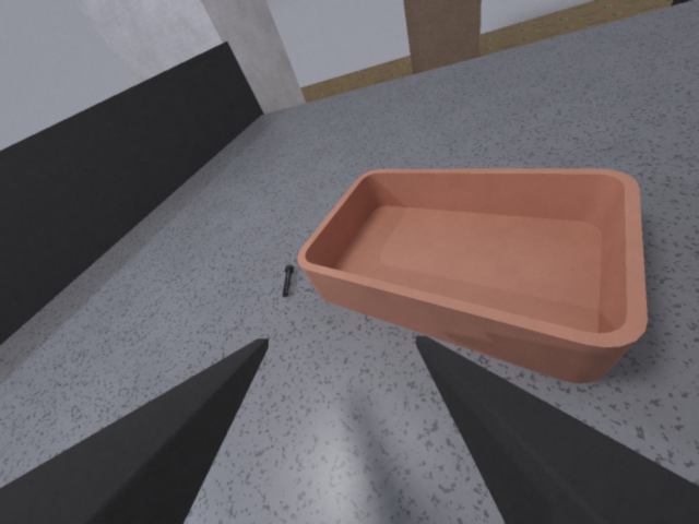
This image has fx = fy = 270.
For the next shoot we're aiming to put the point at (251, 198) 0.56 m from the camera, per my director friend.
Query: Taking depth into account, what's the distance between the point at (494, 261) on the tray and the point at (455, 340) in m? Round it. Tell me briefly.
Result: Around 0.08 m.
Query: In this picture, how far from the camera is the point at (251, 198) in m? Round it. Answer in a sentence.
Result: It's 0.46 m away.
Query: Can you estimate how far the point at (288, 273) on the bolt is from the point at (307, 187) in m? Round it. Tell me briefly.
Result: About 0.18 m, straight-line.
